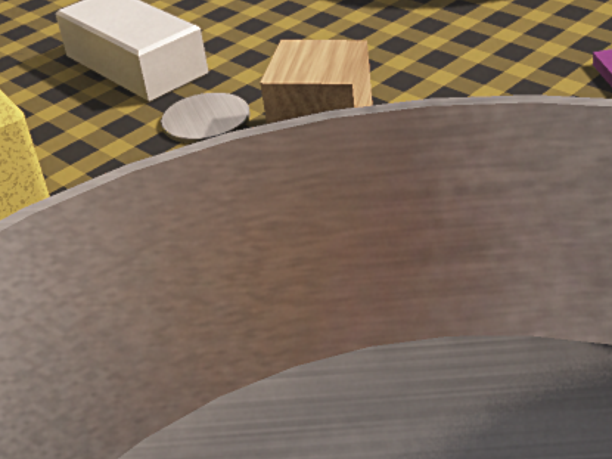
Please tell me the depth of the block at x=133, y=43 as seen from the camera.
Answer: The camera is 299 millimeters from the block at x=133, y=43.
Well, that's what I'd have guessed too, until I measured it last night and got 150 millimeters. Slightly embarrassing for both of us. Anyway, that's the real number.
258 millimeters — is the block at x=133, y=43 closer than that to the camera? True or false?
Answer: true
